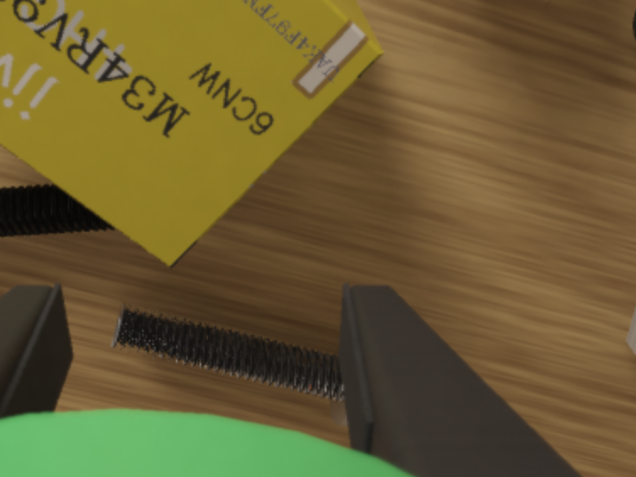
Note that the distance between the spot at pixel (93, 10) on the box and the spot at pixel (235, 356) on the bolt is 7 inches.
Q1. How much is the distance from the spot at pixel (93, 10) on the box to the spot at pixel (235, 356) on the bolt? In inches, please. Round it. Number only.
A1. 7

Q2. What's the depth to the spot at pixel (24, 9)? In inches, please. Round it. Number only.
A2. 7

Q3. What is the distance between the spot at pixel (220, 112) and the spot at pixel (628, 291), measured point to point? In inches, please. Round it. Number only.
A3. 9

